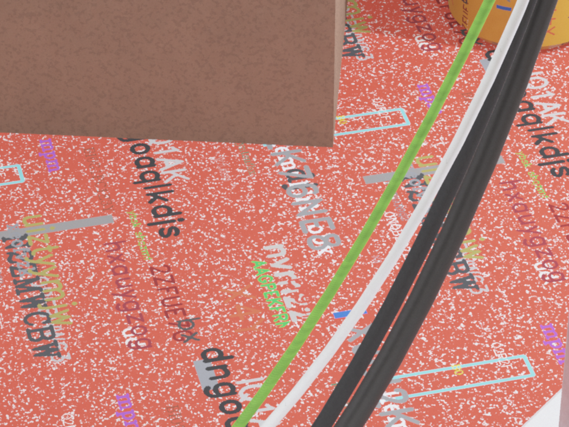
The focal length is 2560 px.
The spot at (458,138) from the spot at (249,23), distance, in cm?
37.7
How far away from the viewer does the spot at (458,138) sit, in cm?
81.3
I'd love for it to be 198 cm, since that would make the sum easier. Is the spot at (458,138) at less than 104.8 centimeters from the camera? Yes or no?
Yes.
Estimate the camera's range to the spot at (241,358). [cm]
109.7
